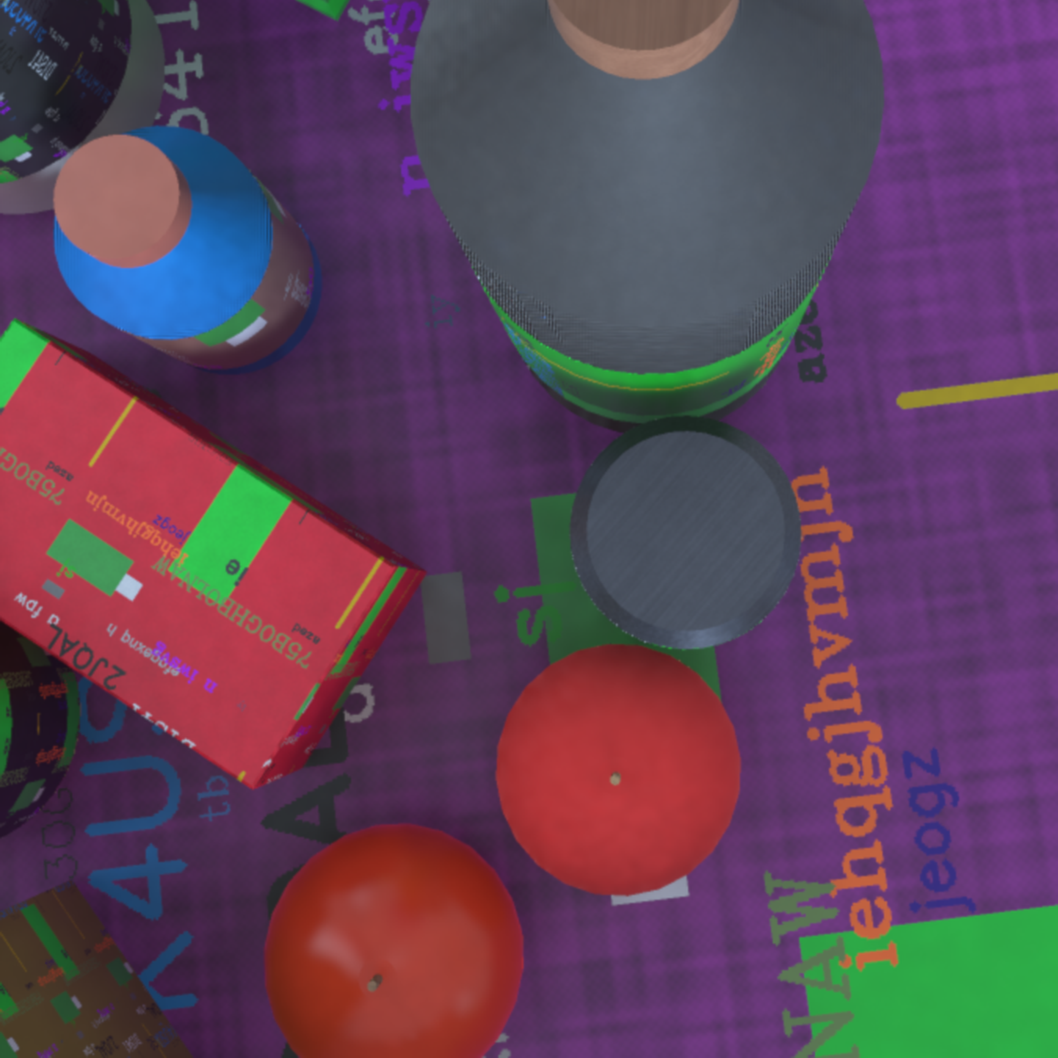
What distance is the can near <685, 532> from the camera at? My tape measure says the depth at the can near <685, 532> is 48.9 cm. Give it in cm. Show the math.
Distance ≈ 48.9 cm (given)
No estimate is needed, so the answer is 48.9 cm.
